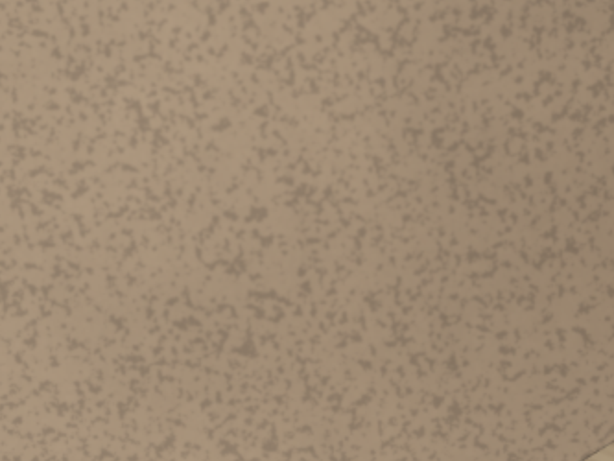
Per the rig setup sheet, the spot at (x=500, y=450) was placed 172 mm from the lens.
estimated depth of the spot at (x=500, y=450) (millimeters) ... 172
